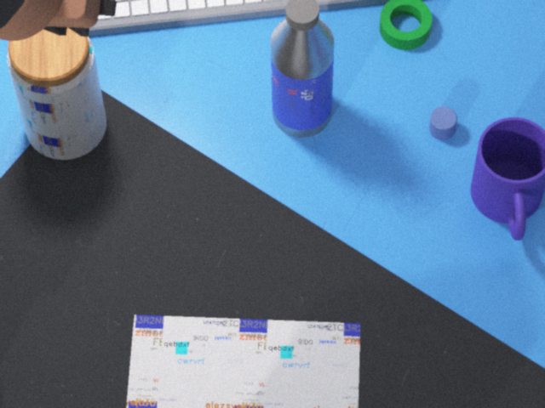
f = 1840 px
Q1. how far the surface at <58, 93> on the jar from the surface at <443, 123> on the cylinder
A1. Around 0.38 m, point to point.

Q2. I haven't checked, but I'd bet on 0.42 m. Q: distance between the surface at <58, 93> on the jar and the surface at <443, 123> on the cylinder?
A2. approx 0.38 m

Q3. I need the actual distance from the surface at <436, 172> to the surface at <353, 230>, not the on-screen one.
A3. approx 0.1 m

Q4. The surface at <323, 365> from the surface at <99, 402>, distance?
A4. Straight line: 0.21 m.

